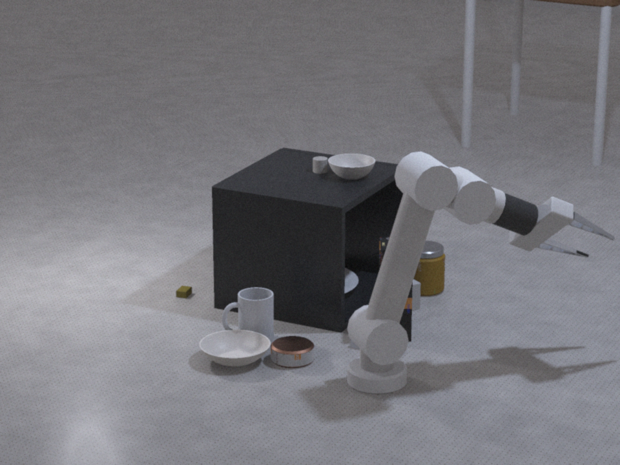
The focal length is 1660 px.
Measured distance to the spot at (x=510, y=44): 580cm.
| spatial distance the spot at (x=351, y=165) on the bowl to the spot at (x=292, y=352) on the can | 50cm |
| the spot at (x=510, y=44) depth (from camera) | 580cm |
